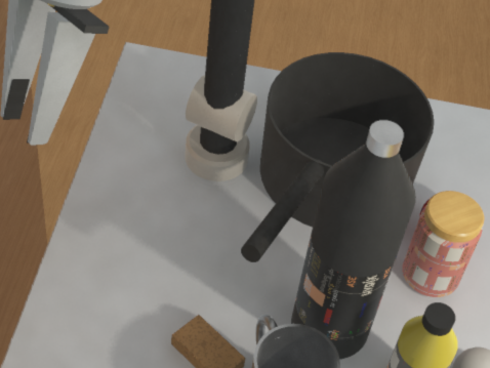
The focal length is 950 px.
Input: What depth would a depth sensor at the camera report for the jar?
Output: 1.029 metres
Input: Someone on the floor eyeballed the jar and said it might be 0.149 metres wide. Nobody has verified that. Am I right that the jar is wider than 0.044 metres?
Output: Yes
